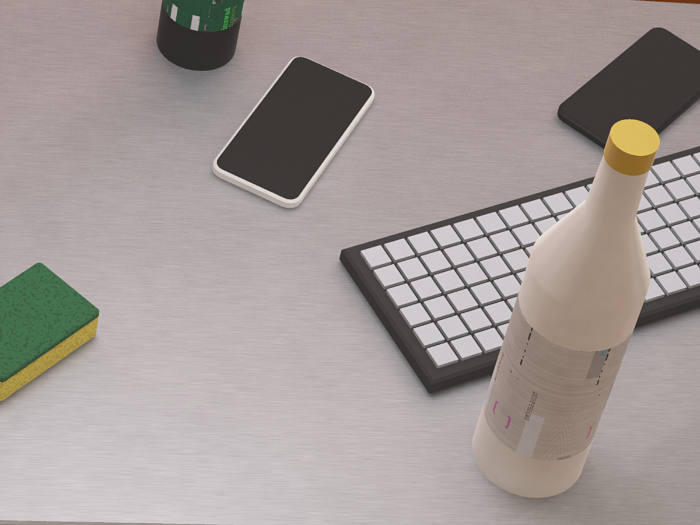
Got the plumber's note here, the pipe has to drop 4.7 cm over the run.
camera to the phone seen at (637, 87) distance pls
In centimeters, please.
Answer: 208 cm
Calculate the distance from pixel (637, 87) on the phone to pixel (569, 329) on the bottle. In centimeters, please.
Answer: 44 cm
